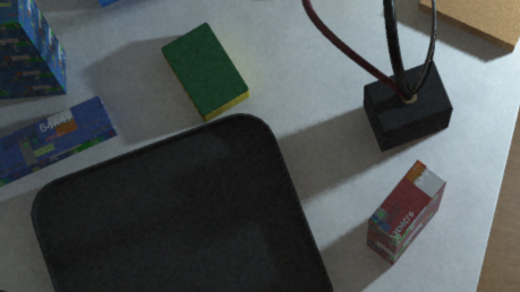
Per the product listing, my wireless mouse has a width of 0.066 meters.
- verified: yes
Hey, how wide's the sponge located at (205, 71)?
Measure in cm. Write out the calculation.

Depth ~ 193.6 cm
Opposite edges: (183, 86), (228, 58)
Size in the image = sqrt((228 - 183)**2 + (86 - 58)**2) = 53 px
Focal length ~ 1560 px
True size = depth * size in the image / focal length = 193.6 * 53 / 1560 = 6.6 cm
